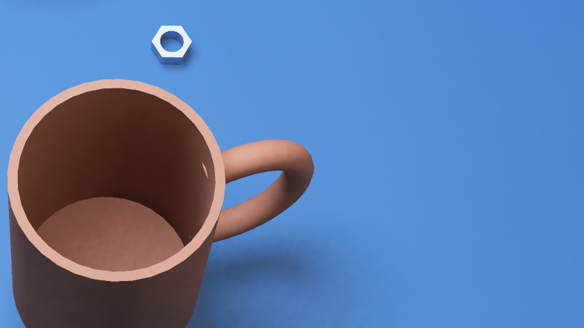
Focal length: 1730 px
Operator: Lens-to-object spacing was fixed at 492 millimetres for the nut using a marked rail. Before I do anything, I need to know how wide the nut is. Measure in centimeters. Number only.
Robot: 1.1
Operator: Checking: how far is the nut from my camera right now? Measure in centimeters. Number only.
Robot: 49.2
